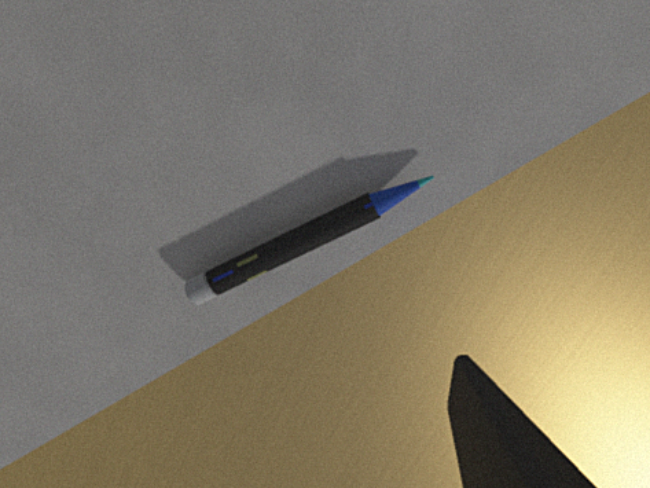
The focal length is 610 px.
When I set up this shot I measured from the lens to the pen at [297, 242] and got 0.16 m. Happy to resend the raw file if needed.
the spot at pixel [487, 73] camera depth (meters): 0.15
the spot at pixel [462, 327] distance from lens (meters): 0.18
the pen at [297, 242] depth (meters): 0.16
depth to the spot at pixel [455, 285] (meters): 0.18
